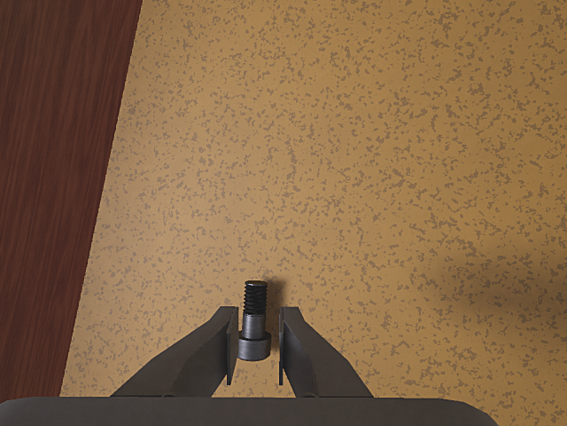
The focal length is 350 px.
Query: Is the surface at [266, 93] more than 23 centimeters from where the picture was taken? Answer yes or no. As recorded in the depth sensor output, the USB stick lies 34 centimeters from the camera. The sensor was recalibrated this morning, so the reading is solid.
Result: yes
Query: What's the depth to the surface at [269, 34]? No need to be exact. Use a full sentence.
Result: Along the camera's viewing axis, the surface at [269, 34] is 32 centimeters out.
